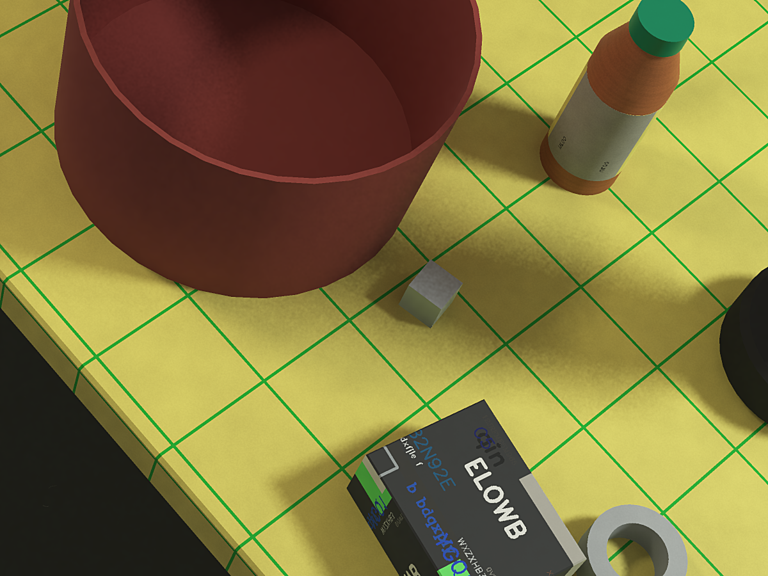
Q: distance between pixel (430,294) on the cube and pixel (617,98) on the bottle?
Approximately 138 millimeters.

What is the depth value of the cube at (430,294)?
1002 millimeters or so.

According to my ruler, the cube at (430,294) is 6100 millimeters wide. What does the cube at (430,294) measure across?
About 22 millimeters, going by the photo. Is 6100 millimeters a typo?

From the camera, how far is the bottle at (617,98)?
Approximately 1007 millimeters.

